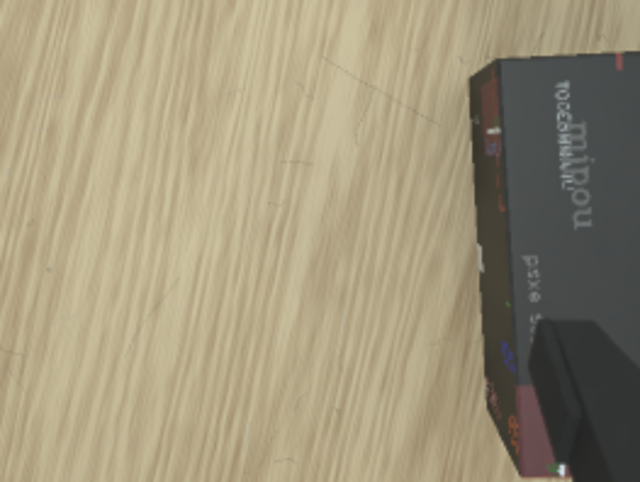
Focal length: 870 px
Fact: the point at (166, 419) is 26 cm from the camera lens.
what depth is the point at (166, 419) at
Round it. 26 cm.
